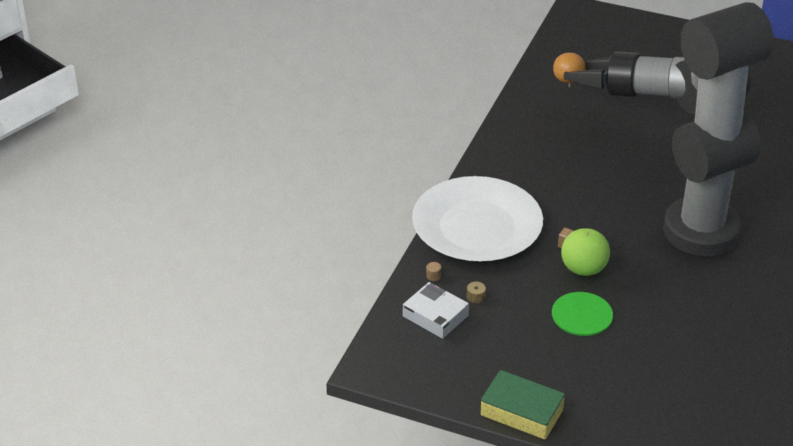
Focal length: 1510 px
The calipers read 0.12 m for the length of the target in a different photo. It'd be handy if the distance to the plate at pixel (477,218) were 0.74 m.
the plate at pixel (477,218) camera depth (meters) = 2.71
